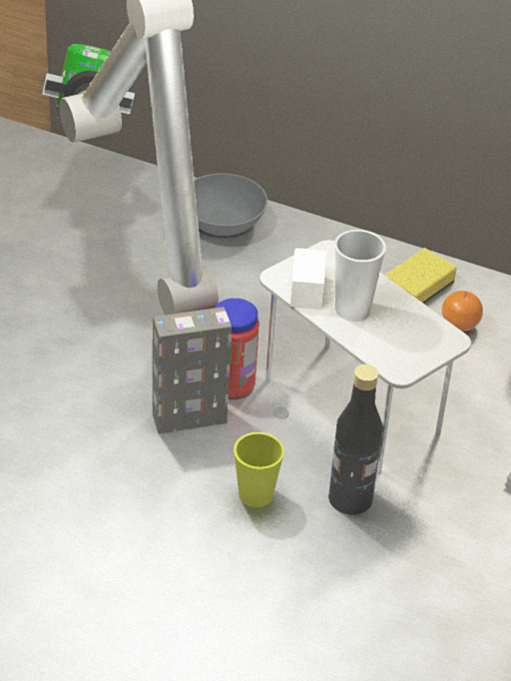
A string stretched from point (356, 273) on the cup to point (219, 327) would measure 0.2 m.
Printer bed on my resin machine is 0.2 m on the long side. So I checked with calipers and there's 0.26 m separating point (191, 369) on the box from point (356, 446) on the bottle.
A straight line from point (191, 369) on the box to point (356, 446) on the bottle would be 0.26 m long.
